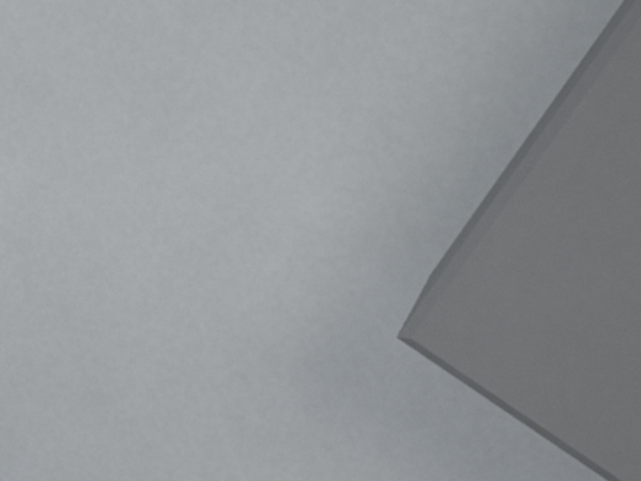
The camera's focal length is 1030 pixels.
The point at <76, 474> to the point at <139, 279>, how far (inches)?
0.9
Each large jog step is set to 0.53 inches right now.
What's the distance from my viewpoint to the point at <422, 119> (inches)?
3.6
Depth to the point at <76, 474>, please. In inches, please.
4.2
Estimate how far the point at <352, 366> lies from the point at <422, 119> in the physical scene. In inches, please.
0.9
